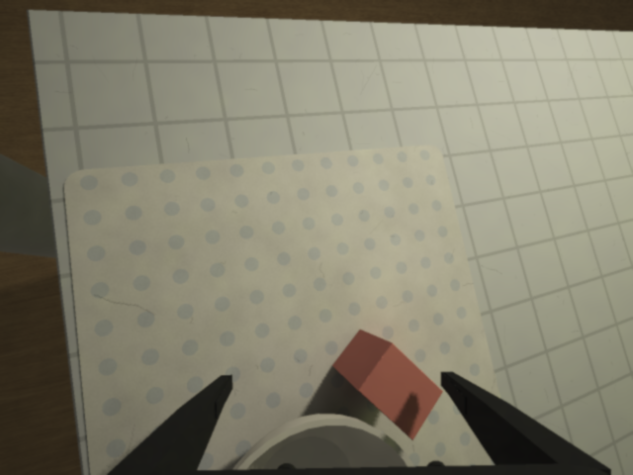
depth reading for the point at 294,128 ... 19.9 cm.
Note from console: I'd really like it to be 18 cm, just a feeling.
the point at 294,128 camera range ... 19.9 cm.
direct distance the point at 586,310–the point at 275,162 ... 28.7 cm.
